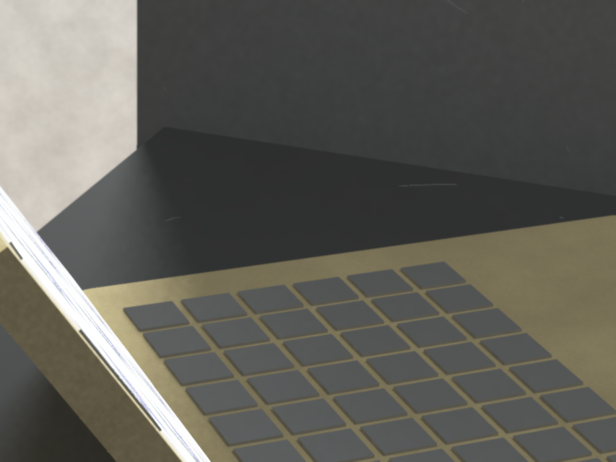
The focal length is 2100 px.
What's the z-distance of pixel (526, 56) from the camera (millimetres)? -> roughly 776 millimeters
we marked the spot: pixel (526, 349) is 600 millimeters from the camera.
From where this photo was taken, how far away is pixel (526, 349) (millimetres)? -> 600 millimeters
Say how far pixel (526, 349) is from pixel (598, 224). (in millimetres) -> roughly 103 millimeters
